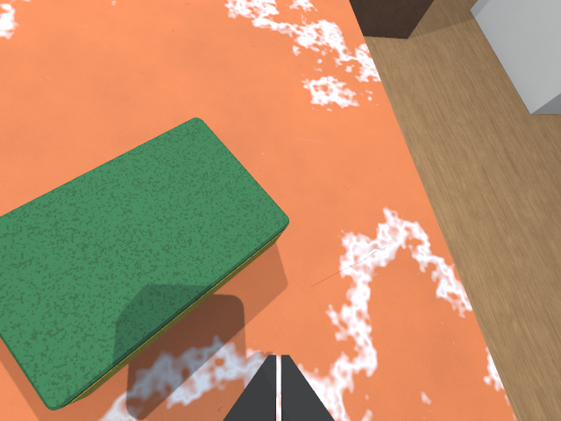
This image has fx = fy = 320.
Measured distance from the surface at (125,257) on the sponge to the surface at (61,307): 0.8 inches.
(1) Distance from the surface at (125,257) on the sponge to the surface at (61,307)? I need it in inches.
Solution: It comes to 0.8 inches.
